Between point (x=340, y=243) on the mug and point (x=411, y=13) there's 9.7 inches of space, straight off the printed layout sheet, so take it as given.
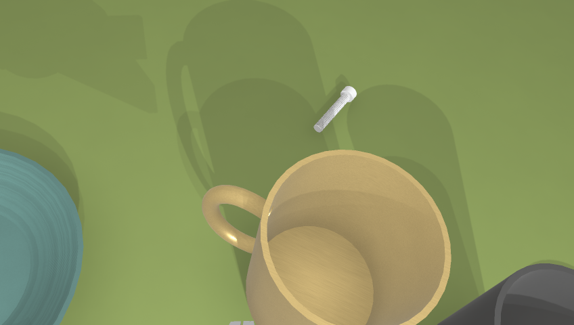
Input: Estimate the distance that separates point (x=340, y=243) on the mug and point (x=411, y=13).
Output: 9.7 inches
